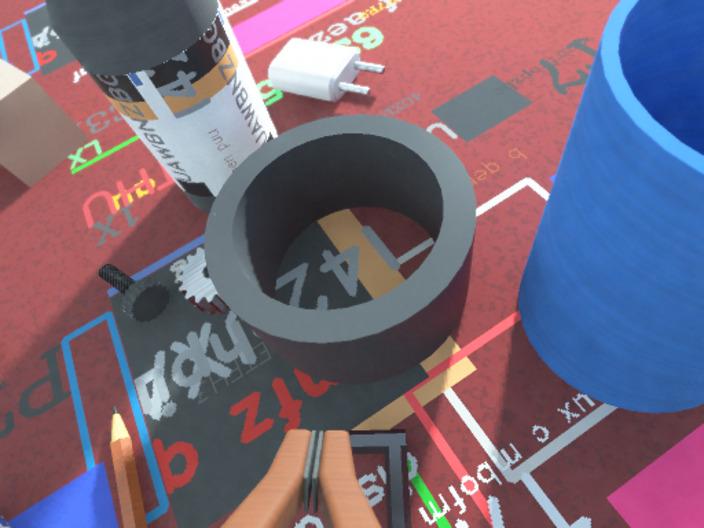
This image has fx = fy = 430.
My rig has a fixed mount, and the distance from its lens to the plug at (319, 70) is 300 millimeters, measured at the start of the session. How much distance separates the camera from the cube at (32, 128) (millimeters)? 311 millimeters
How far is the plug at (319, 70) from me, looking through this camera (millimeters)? 300 millimeters
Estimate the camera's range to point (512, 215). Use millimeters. 239 millimeters
